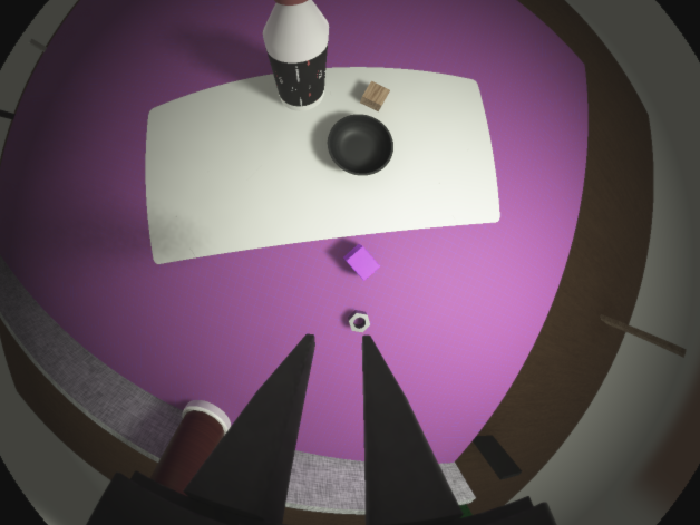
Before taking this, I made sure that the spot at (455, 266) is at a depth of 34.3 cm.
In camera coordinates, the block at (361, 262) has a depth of 29.4 cm.
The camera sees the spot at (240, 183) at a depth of 28.8 cm.
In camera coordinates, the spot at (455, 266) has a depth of 34.3 cm.
